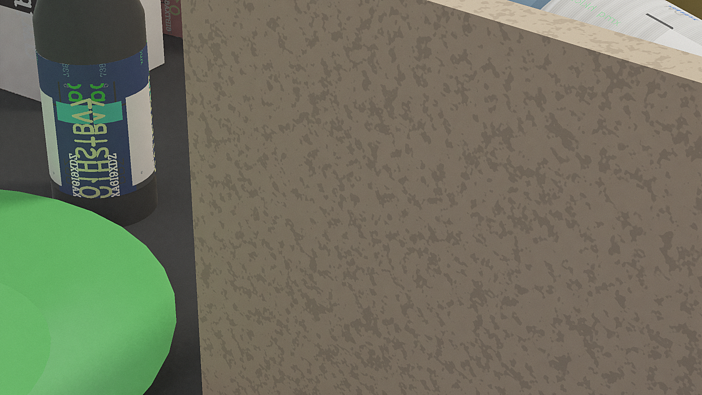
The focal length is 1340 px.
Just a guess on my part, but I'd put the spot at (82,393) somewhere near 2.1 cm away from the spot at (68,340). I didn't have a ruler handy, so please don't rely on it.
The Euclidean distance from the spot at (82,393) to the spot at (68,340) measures 4 cm.
